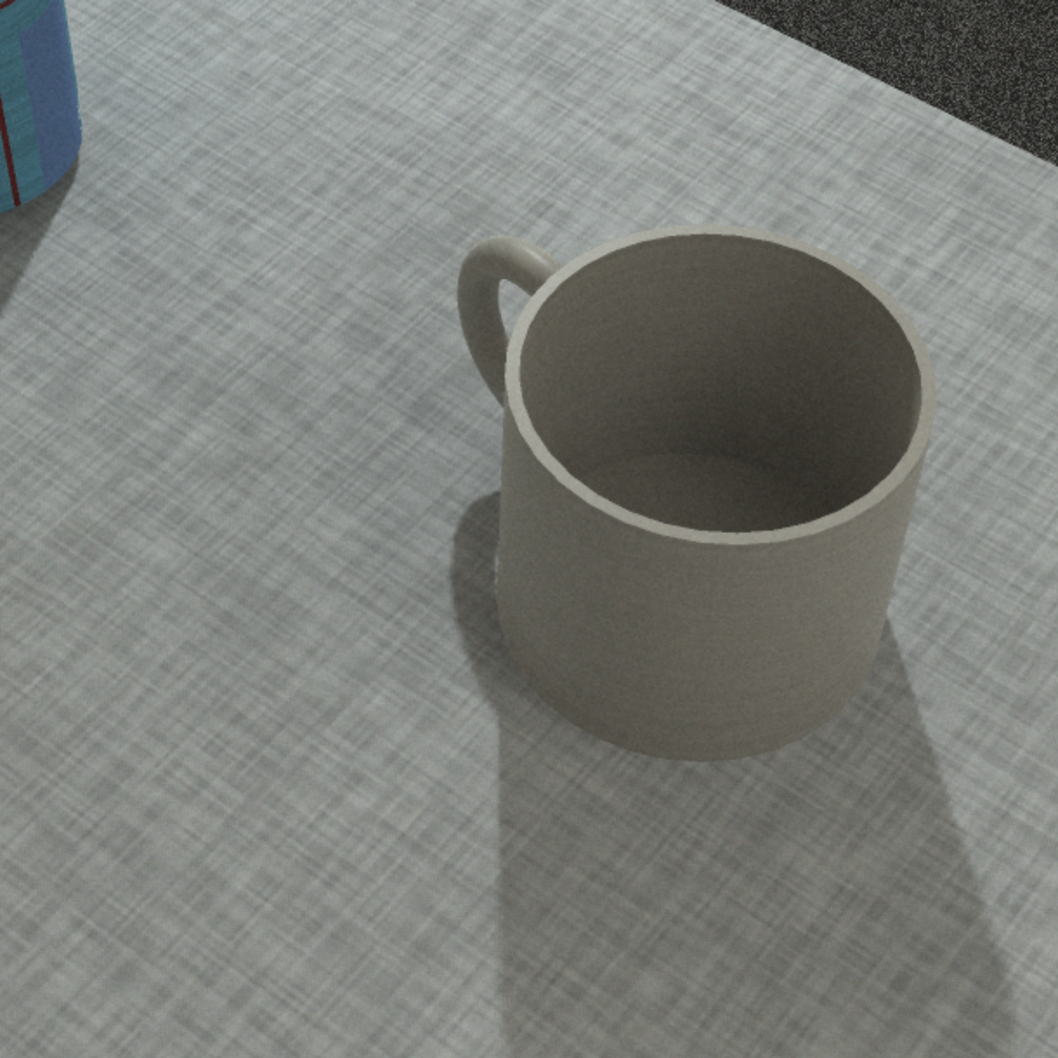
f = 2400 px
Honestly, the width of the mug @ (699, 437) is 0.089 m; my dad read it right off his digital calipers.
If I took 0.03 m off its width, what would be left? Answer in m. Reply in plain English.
It works out to 0.059 m.
